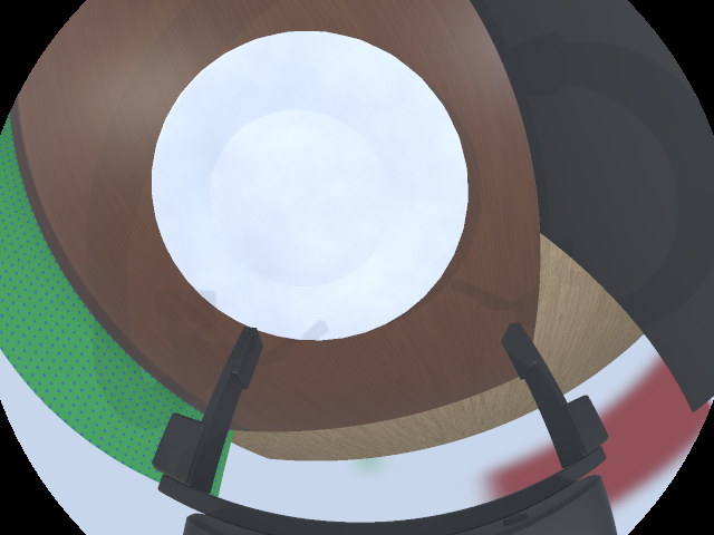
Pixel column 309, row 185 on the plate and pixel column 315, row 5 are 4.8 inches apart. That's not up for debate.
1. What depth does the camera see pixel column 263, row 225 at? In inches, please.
6
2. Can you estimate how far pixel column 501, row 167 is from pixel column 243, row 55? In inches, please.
6.8
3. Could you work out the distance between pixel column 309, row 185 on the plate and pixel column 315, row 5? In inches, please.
4.8
